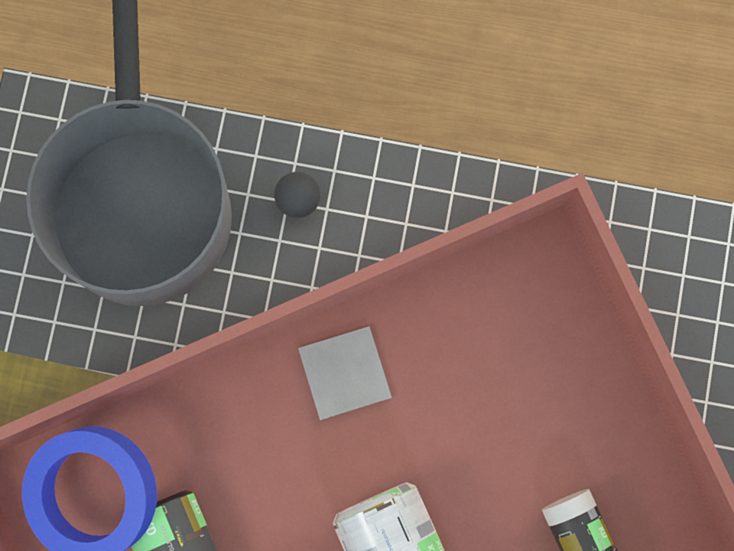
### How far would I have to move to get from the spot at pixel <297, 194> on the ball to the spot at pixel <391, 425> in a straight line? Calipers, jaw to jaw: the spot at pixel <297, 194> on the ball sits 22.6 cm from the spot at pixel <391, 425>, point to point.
22.6 cm.

